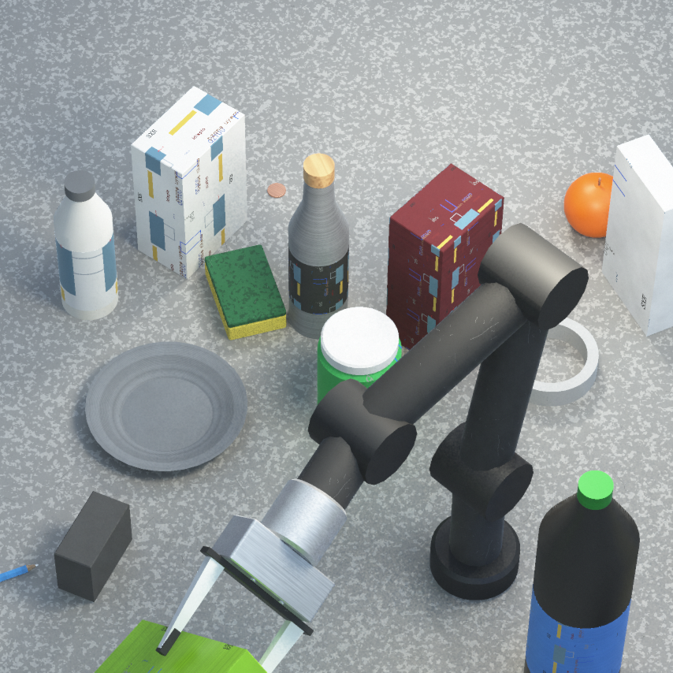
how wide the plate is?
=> Approximately 0.16 m
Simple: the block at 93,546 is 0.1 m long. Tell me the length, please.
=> 0.1 m
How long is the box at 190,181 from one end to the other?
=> Approximately 0.19 m
